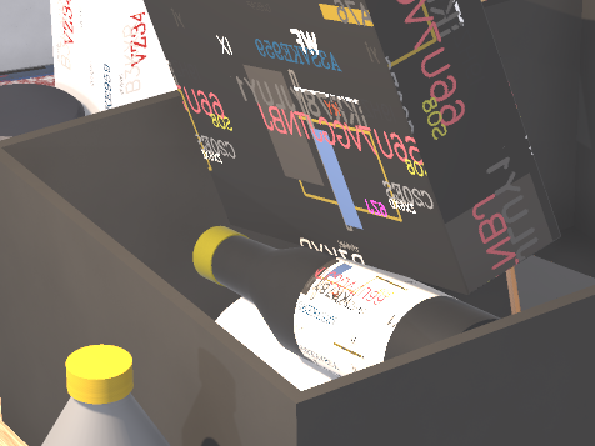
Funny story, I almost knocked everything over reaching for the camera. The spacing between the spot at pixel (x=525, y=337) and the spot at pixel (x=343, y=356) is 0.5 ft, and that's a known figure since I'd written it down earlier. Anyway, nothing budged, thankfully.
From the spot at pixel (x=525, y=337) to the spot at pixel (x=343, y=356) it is 0.5 ft.
